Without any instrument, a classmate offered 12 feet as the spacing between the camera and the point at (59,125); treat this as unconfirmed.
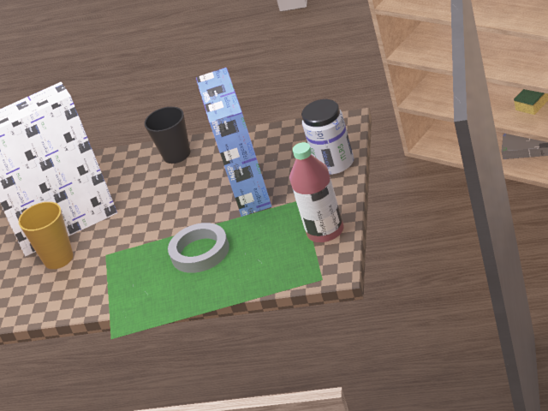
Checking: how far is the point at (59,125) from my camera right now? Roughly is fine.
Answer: The camera is 9 feet from the point at (59,125).
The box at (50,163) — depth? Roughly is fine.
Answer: The depth is 9 feet.
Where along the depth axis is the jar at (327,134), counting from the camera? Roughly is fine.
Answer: Somewhere near 9 feet.
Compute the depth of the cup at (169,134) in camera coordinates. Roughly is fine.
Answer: It's about 9 feet away.
